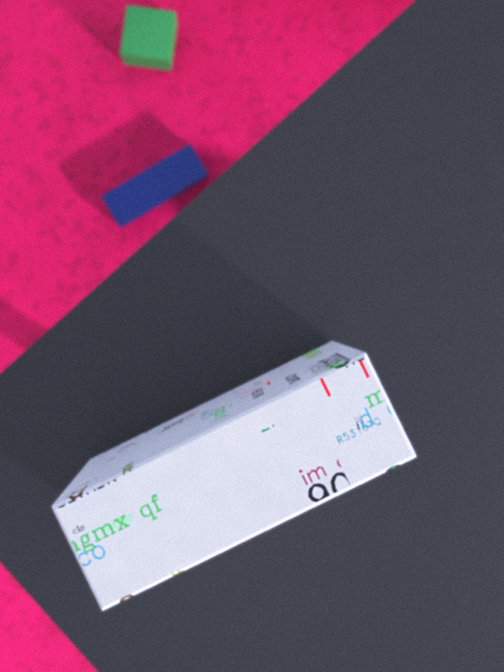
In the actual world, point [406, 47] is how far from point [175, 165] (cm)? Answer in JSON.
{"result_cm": 39.7}
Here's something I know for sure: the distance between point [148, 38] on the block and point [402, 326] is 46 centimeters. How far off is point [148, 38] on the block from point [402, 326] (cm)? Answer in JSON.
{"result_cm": 46}
